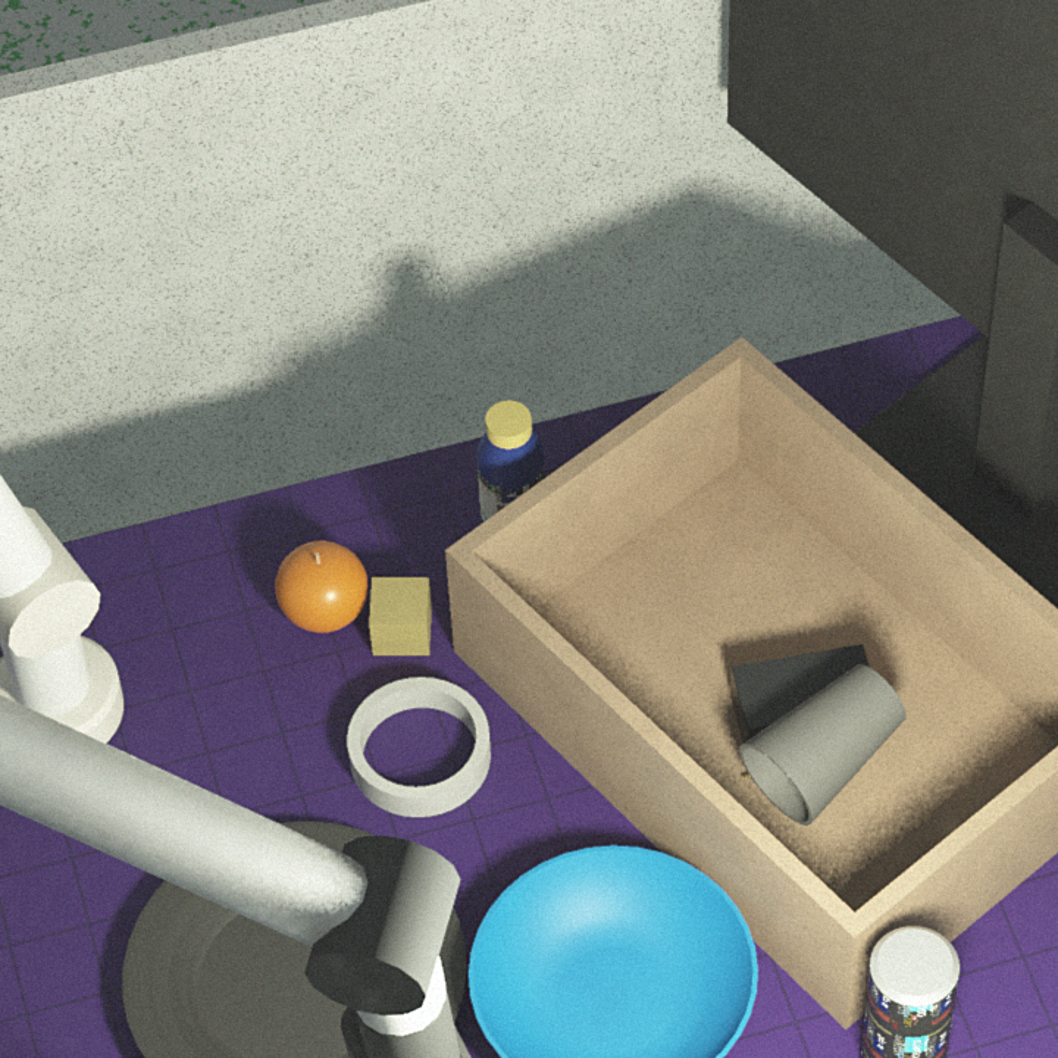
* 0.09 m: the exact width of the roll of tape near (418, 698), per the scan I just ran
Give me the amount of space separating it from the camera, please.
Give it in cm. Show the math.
Physical span ≈ 9.0 cm, as given
Edges: (348, 747), (490, 747)
Span in the image = 490 - 348 = 142 px
Focal length ≈ 3580 px
Distance = focal length * physical span / span in the image = 3580 * 9.0 / 142 = 226.9 cm
